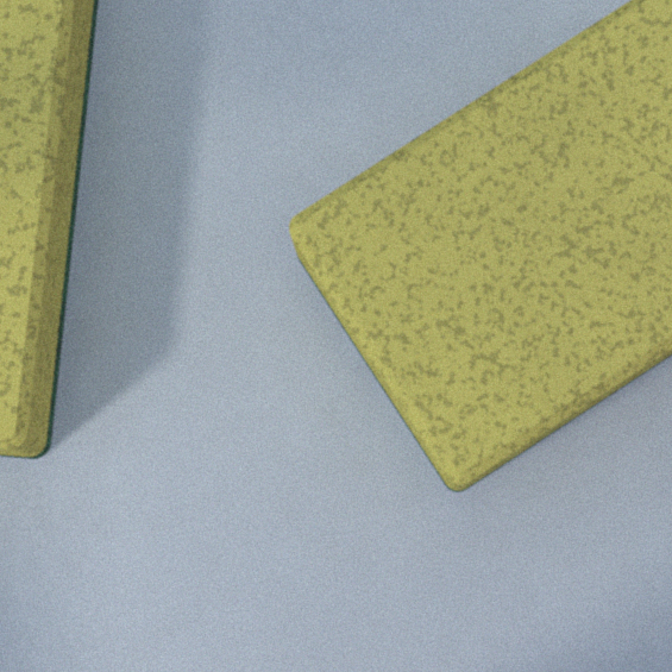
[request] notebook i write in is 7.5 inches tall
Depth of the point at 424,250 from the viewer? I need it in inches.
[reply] 18.2 inches
